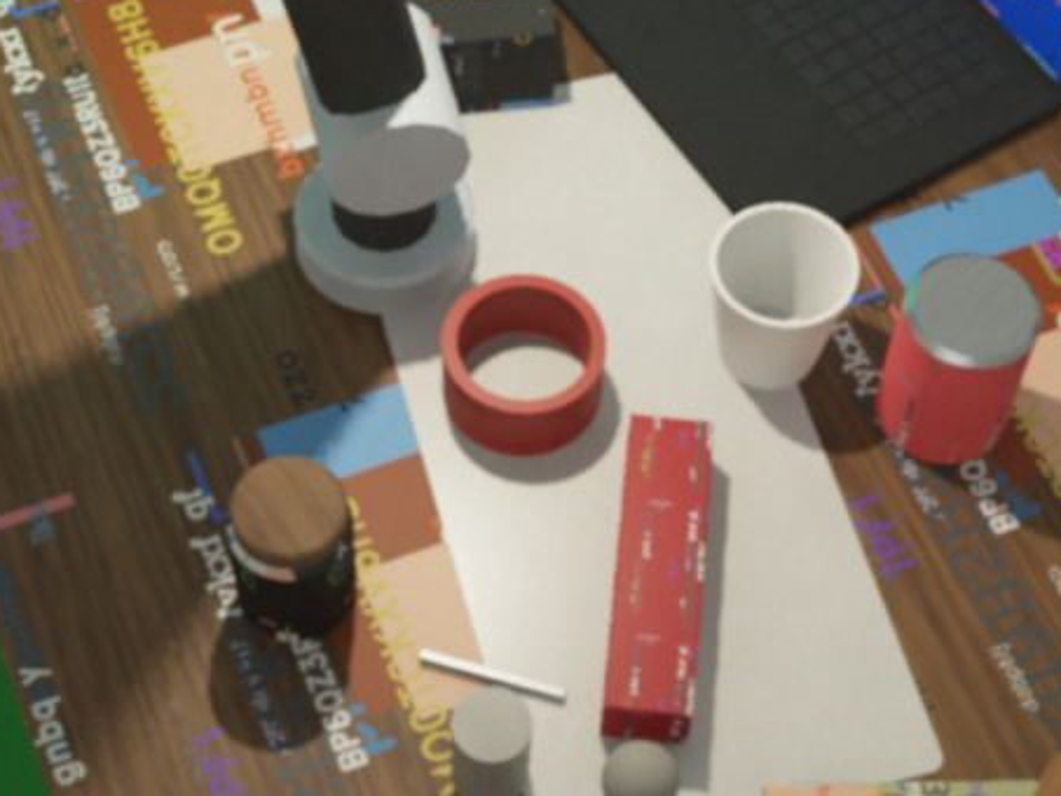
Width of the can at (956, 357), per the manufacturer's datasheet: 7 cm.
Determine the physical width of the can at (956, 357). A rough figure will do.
7 cm wide.
